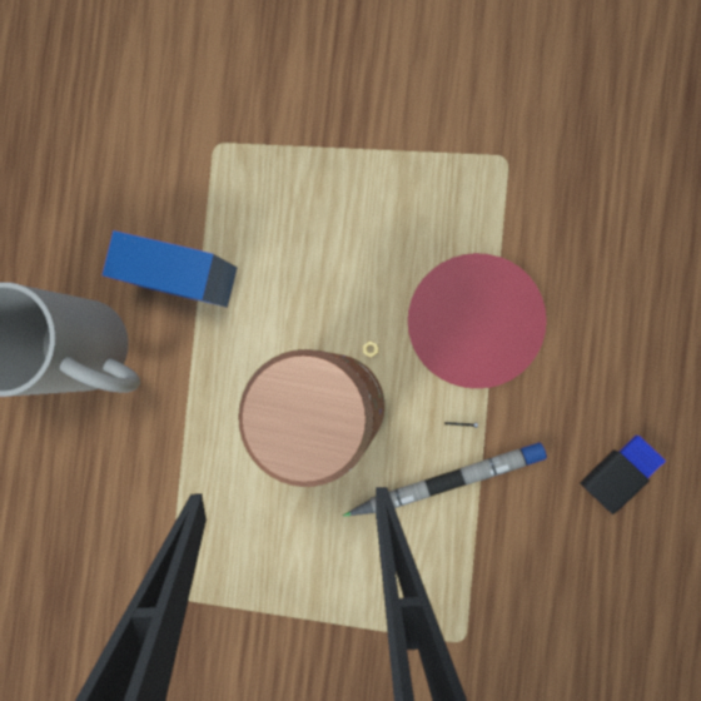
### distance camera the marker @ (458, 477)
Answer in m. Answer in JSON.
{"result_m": 0.376}

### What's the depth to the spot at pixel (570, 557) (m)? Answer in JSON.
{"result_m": 0.377}

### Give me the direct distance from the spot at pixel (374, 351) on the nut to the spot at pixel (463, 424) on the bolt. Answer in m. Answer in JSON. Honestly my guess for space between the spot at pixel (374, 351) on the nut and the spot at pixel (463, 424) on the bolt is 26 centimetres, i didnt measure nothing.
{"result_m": 0.081}

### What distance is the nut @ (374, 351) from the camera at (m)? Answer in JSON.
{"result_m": 0.393}

